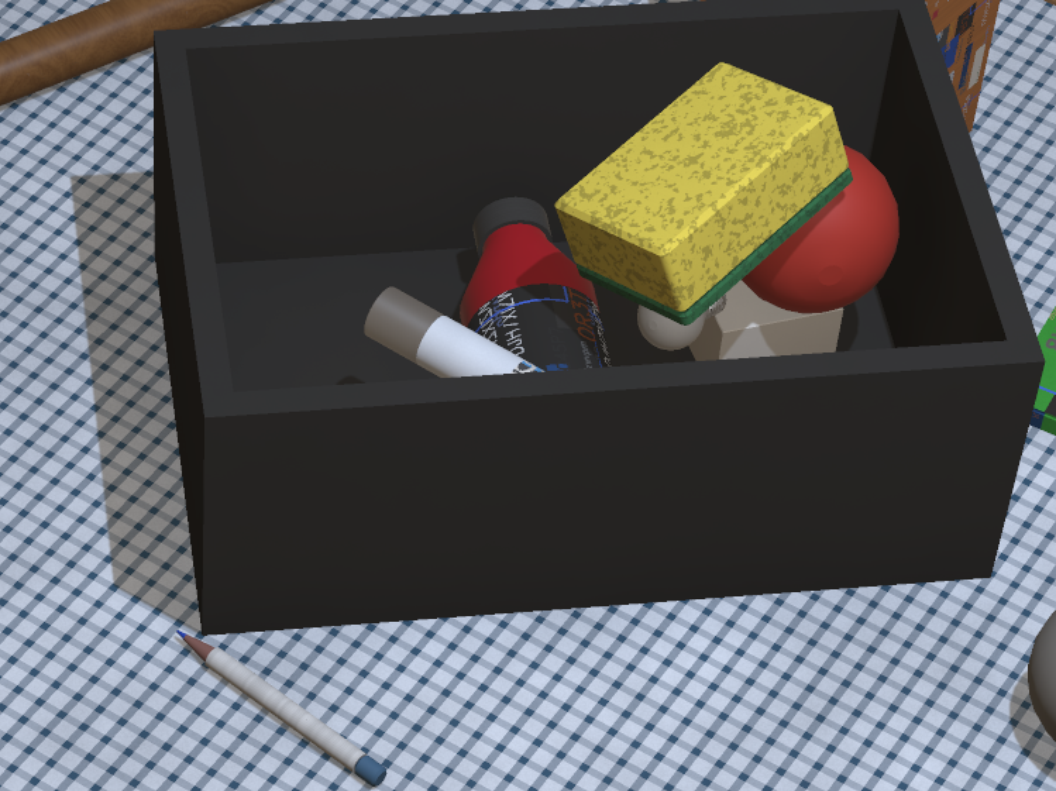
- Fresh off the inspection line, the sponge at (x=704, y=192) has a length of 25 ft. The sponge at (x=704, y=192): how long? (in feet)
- About 0.3 ft, going by the photo. Is 25 ft a typo?
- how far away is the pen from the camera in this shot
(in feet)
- 4.5 ft.
